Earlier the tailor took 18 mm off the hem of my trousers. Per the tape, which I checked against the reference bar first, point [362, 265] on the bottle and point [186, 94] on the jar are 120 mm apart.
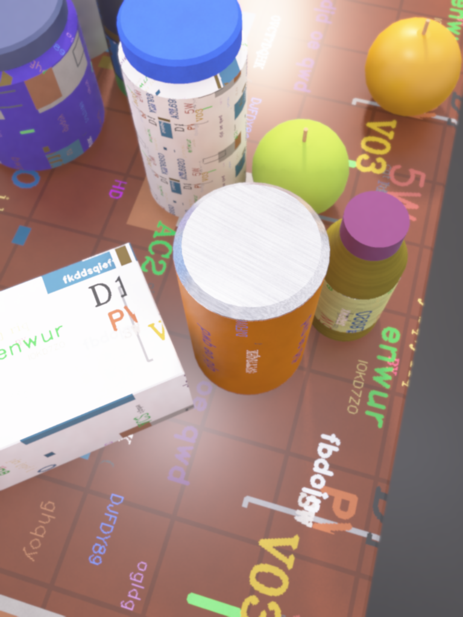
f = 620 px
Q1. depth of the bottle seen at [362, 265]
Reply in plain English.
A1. The camera is 299 mm from the bottle seen at [362, 265].

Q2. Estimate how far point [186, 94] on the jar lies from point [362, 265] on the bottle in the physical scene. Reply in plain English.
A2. According to the information above, 120 mm.

